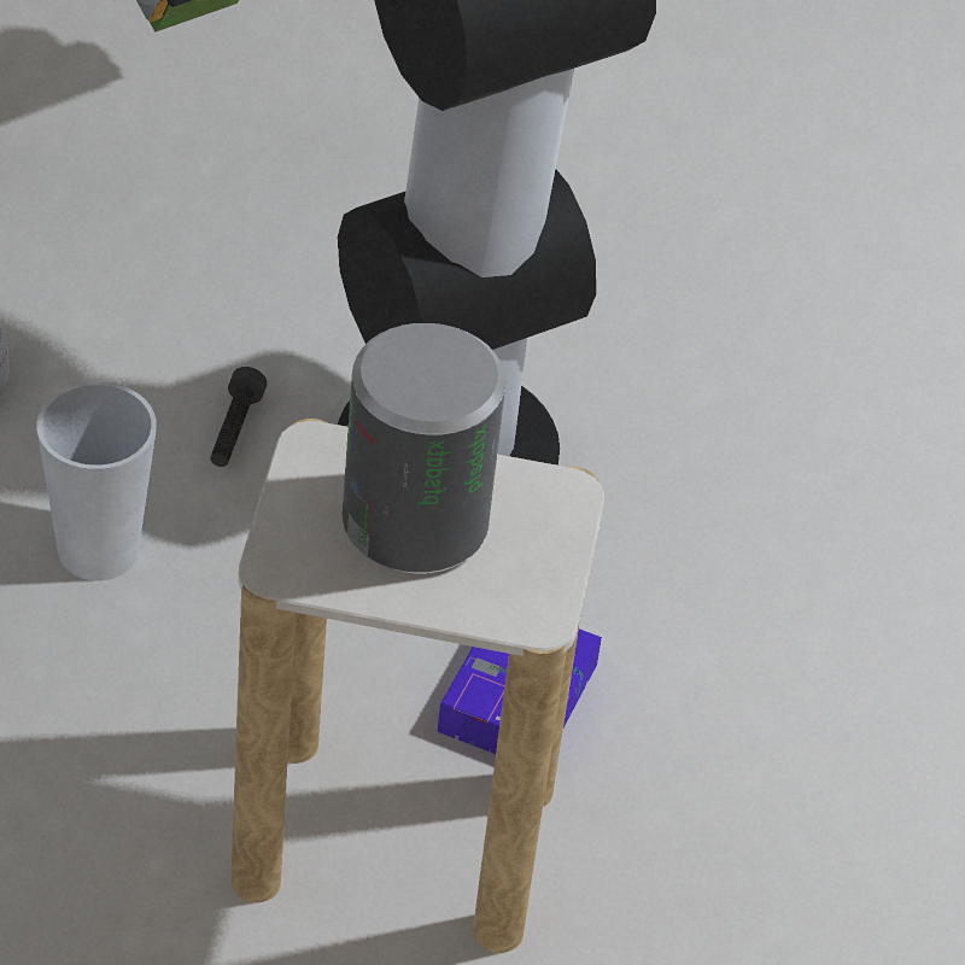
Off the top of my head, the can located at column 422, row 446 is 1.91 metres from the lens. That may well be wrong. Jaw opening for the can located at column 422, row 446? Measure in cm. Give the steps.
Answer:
Distance: about 160.3 cm
Endpoints: (348, 442), (496, 453)
Size in the image = sqrt((496 - 348)^2 + (453 - 442)^2) = 148 px
Focal length: about 3310 px
Physical size = distance * size in the image / focal length = 160.3 * 148 / 3310 = 7.2 cm
